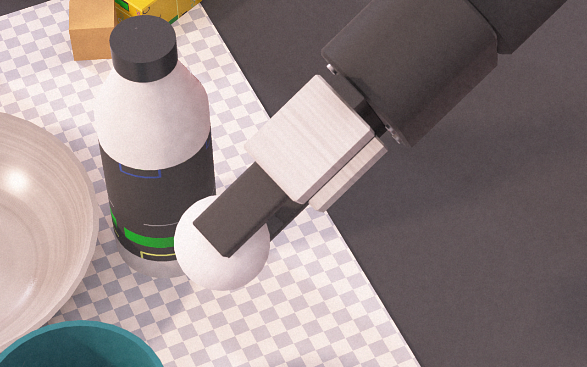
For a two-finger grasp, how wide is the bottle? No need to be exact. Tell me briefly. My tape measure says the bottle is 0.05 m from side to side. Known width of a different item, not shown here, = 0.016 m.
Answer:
0.05 m
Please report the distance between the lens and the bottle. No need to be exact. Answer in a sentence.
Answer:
The depth is 0.64 m.
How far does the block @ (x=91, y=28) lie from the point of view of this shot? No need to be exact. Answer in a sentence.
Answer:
That's 0.79 m.
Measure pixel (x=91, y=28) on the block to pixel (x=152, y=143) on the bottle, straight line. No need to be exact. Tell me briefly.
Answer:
Straight line: 0.17 m.
